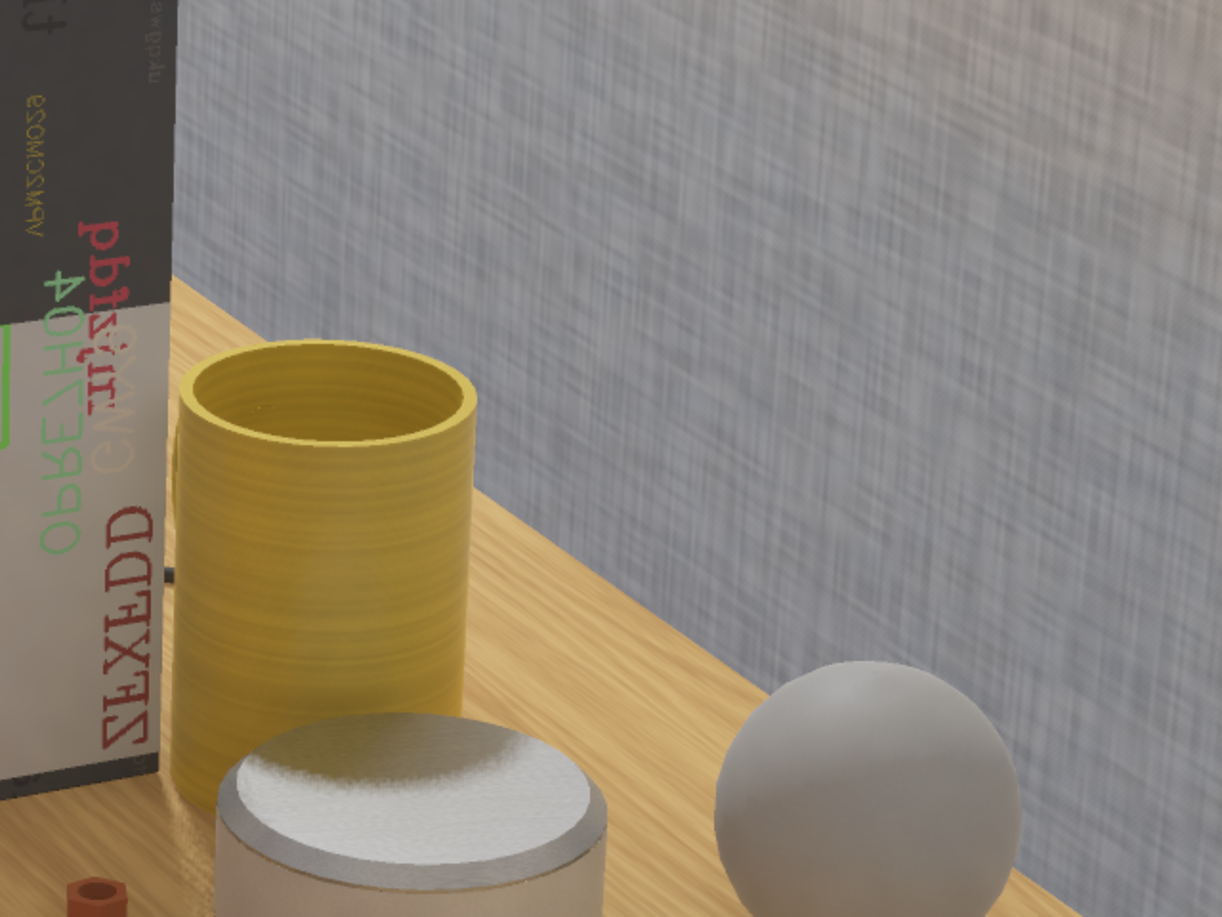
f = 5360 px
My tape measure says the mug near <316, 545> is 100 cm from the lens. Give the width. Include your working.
Depth ~ 100.0 cm (given)
Edge pixels: (173, 577), (465, 579)
Apparent span = sqrt((465 - 173)**2 + (579 - 577)**2) = 292 px
Real span = depth * apparent span / focal length = 100.0 * 292 / 5360 = 5.4 cm
